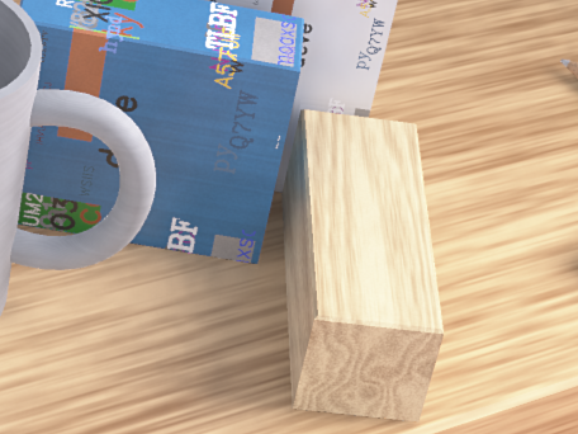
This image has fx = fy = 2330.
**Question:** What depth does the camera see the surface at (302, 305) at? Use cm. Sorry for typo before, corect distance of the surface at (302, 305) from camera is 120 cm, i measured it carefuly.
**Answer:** 120 cm.

